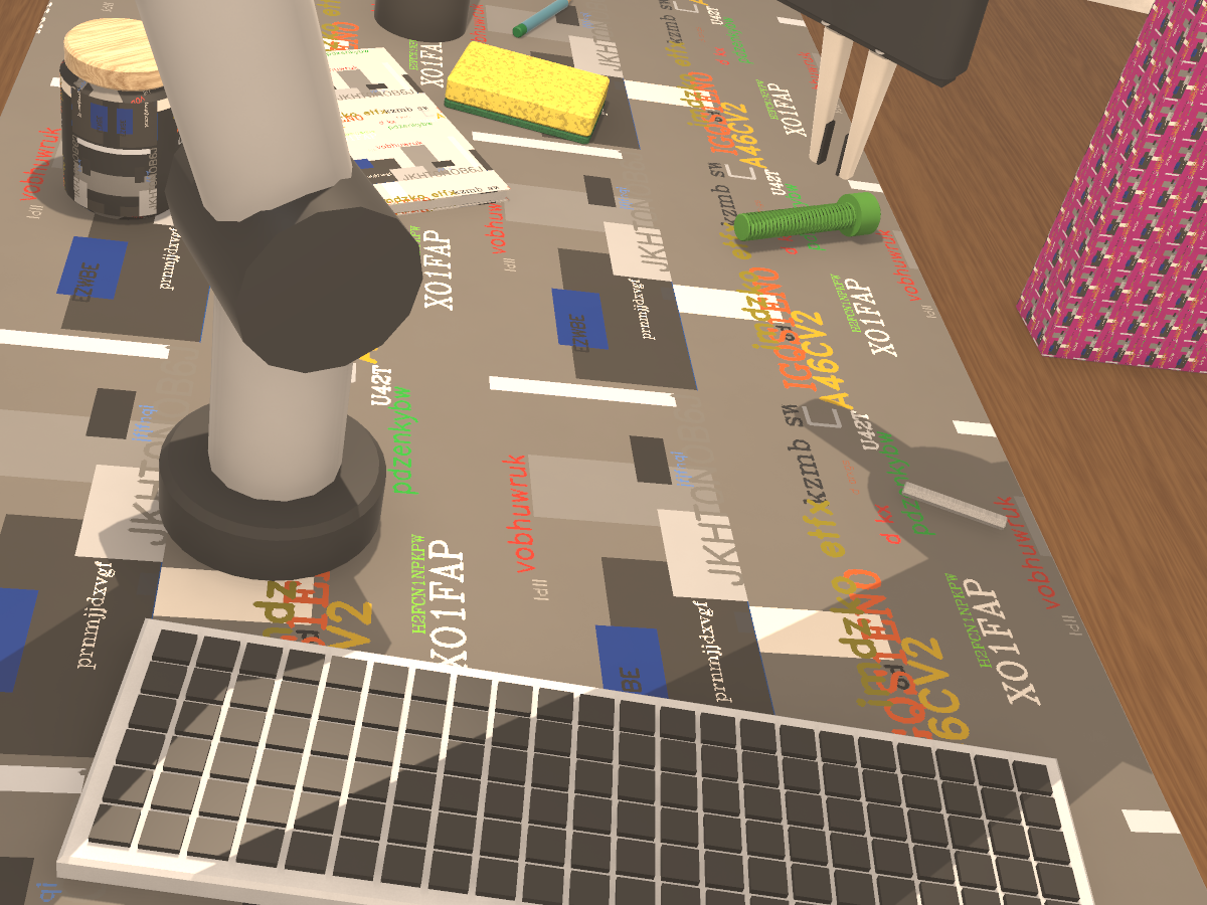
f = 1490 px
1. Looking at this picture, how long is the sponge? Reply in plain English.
It comes to about 116 mm.
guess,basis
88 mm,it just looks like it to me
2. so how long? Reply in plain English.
About 116 mm, I think.
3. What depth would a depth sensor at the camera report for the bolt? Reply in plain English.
The camera is 1057 mm from the bolt.
